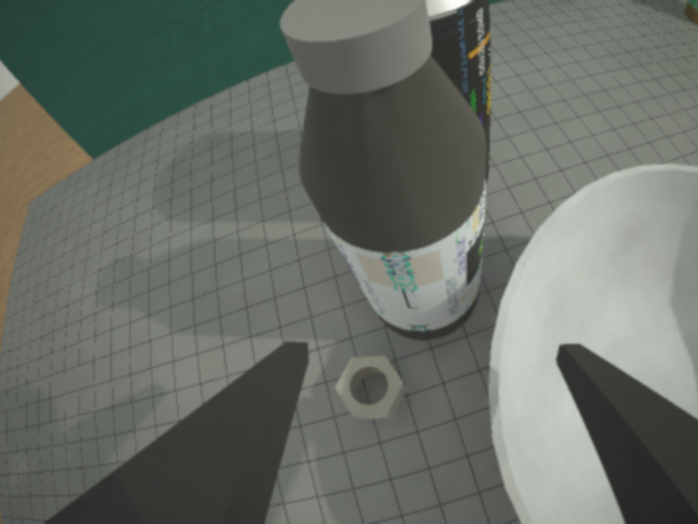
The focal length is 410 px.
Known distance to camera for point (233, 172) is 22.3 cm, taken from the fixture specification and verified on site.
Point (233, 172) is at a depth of 22.3 cm.
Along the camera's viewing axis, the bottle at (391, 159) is 7.2 cm out.
